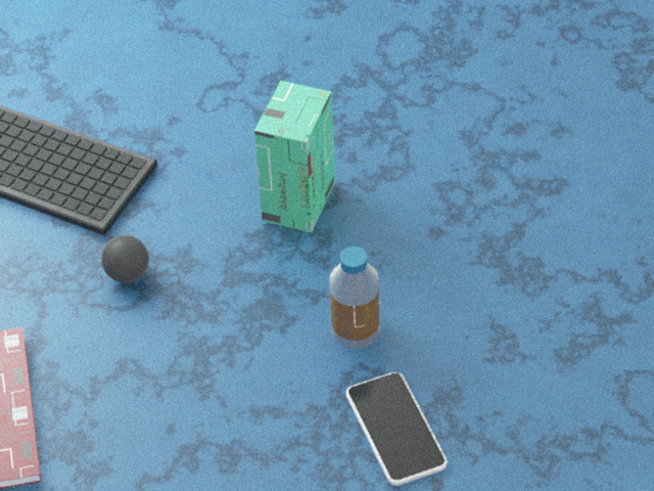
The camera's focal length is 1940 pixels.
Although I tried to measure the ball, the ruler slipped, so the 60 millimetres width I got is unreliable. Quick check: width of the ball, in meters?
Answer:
About 0.05 m.
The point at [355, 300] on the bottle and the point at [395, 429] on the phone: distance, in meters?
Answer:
I'd say 0.15 m.
